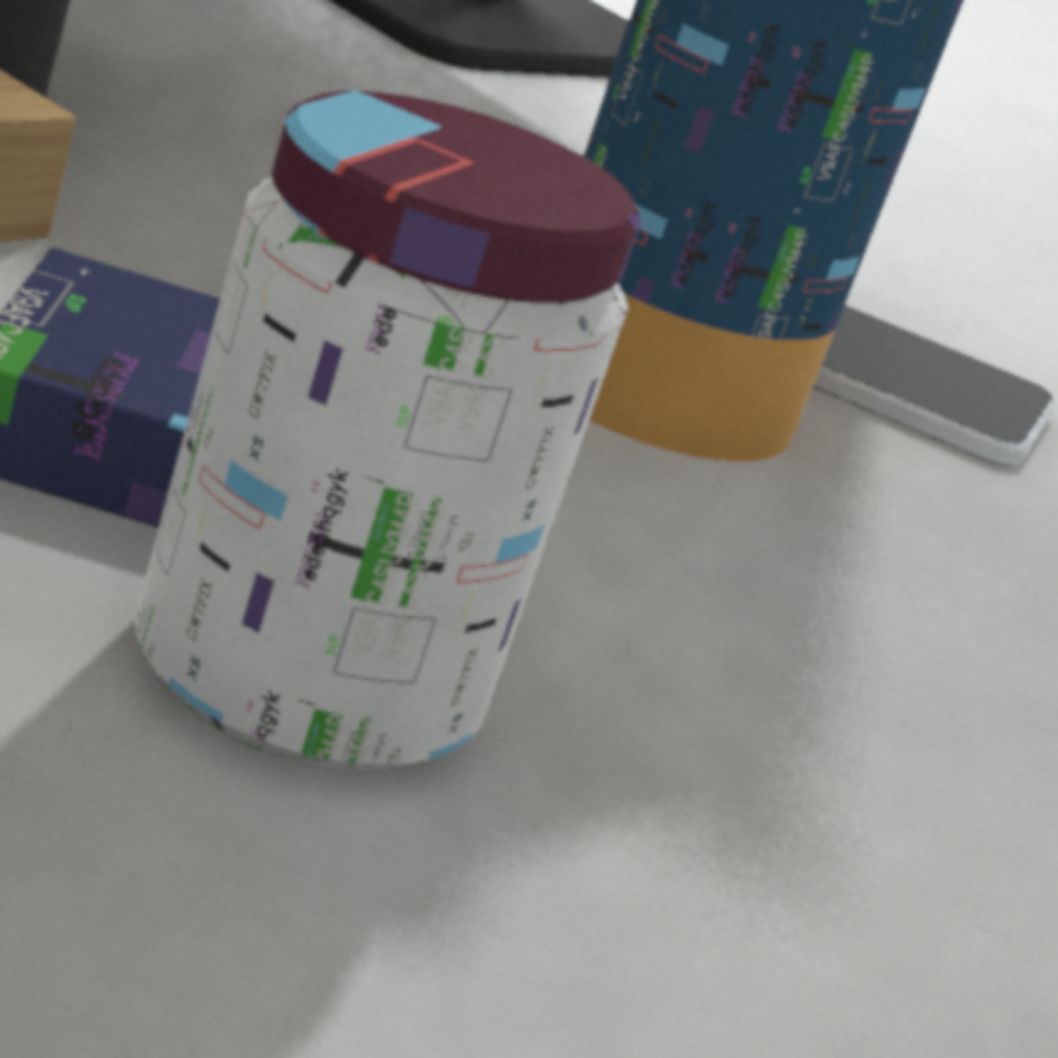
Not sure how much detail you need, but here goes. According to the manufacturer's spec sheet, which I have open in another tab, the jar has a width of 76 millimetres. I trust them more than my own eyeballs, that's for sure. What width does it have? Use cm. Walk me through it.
Physical span: about 7.6 cm (from the question)
There's nothing to calculate: the width is 7.6 cm.
